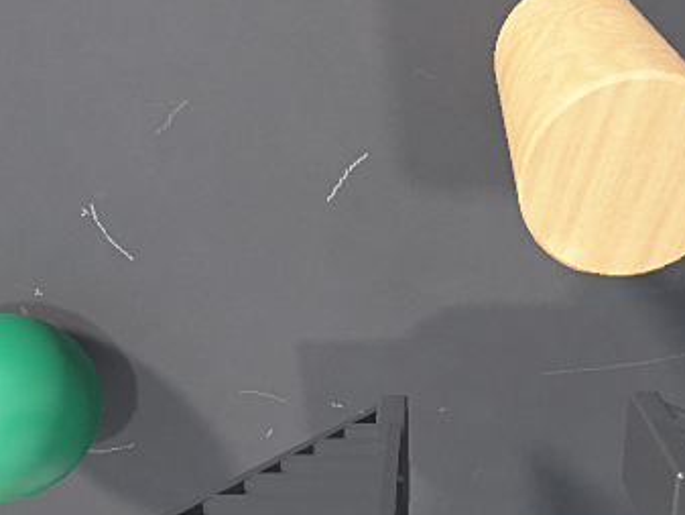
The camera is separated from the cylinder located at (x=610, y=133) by 89 mm.
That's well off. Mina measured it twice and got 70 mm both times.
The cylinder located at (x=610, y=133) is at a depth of 70 mm.
